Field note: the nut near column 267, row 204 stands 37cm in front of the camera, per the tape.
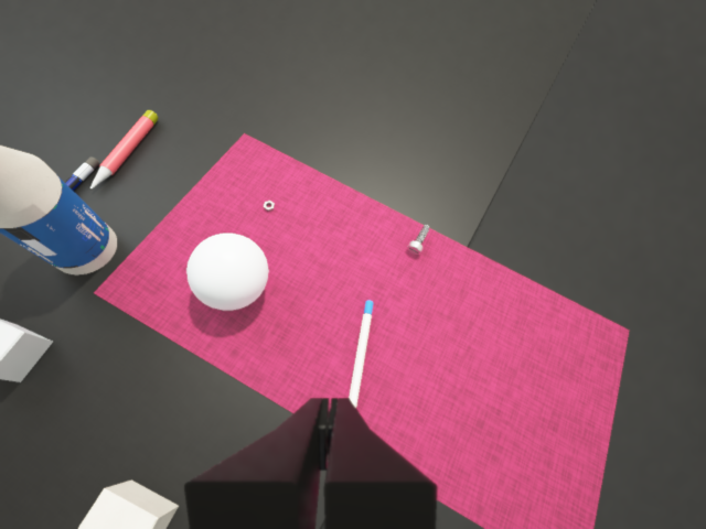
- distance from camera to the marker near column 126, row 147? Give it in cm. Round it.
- approximately 37cm
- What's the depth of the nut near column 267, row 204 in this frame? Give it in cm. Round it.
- 37cm
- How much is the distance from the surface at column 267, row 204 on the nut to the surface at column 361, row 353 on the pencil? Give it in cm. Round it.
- approximately 18cm
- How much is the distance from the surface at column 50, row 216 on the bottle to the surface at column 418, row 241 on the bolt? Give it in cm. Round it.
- approximately 30cm
